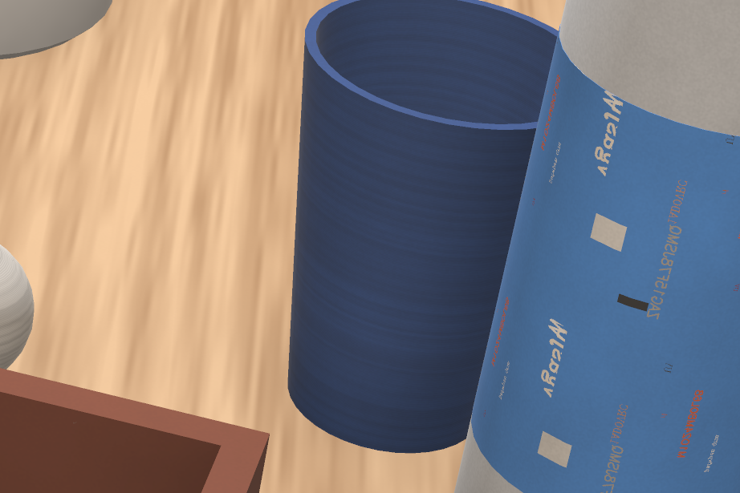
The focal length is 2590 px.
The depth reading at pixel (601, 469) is 0.62 m.
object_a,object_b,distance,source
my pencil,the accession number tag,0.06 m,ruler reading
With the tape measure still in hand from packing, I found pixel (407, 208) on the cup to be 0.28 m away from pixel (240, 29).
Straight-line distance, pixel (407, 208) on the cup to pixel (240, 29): 0.28 m.
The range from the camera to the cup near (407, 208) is 0.66 m.
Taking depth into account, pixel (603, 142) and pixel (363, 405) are 0.14 m apart.
